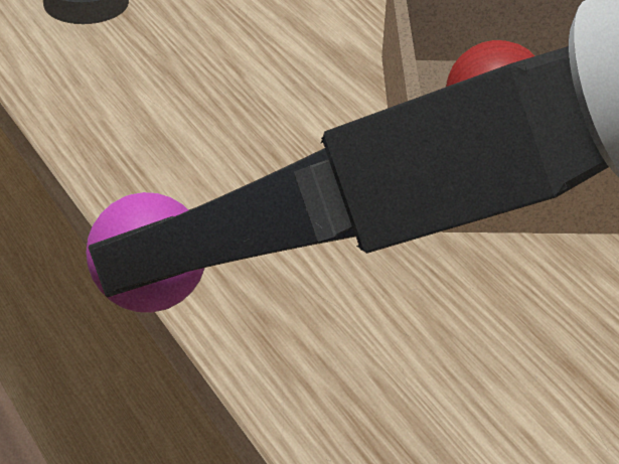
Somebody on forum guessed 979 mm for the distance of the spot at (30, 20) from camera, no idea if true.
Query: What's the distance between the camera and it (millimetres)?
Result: I'd estimate 991 mm.
